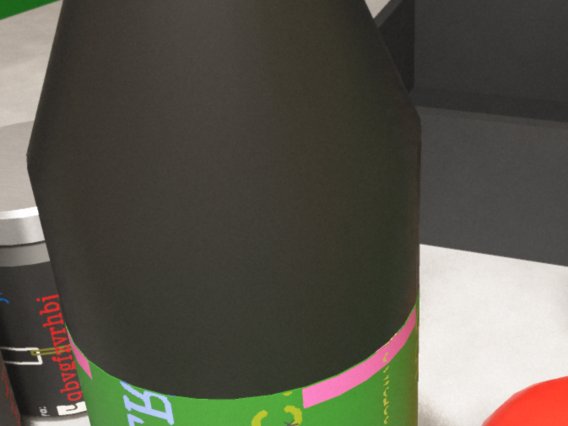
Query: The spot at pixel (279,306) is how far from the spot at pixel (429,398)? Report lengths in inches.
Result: approx. 9.3 inches
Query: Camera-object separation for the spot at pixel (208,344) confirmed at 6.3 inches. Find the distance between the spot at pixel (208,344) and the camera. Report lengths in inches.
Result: 6.3 inches
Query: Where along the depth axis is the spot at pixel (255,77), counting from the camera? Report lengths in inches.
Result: approx. 5.7 inches
